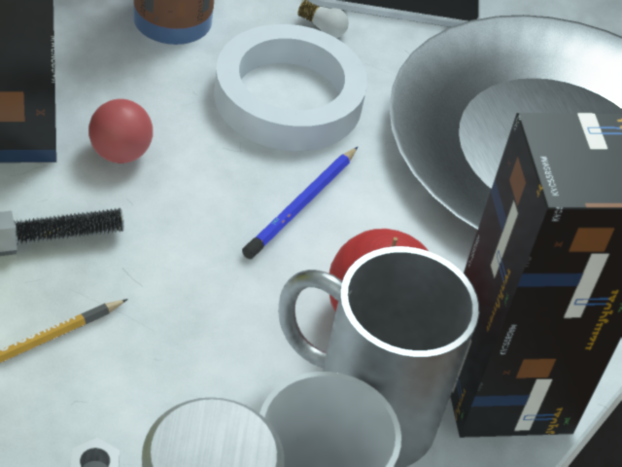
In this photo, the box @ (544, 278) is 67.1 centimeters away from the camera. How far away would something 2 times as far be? 134.2 centimeters
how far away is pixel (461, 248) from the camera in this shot 87.9 centimeters
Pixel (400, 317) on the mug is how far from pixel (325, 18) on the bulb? 31.3 centimeters
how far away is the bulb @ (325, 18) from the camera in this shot 99.2 centimeters
